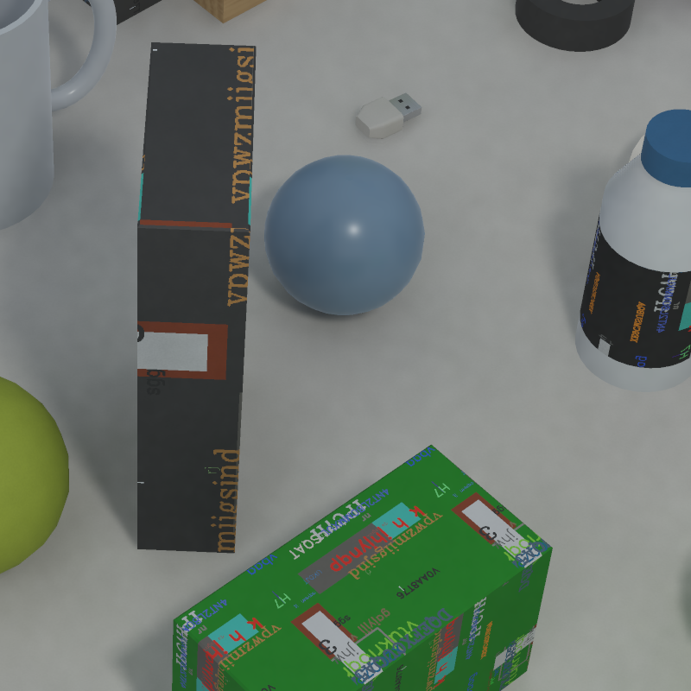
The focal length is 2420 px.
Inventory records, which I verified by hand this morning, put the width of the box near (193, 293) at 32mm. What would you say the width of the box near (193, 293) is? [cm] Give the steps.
Real size = 3.2 cm (from the question)
There's nothing to calculate: the width is 3.2 cm.
